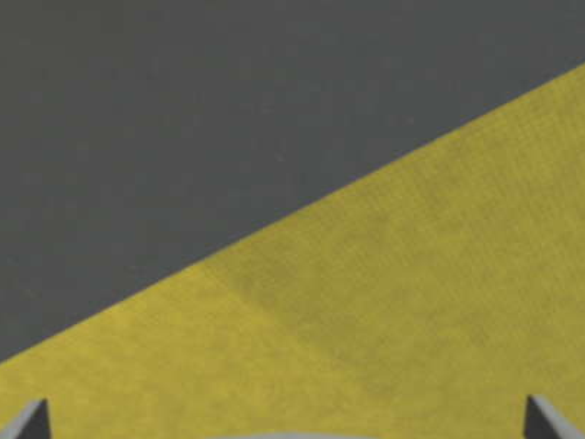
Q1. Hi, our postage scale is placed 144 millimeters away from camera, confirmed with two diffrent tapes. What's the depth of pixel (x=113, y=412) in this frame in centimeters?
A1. 202.7 centimeters

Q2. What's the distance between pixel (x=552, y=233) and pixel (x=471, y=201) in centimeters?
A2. 25.3 centimeters

